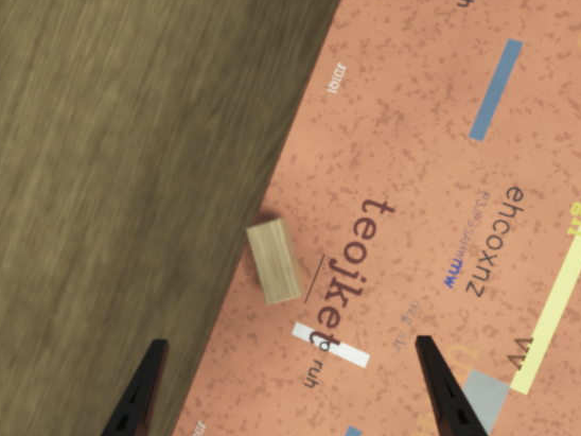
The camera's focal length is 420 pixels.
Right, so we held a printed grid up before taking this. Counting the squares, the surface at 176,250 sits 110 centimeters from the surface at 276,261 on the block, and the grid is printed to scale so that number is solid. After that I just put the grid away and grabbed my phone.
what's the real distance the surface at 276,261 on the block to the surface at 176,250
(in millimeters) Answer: 1100 millimetres
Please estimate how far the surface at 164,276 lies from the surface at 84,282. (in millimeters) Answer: 281 millimetres
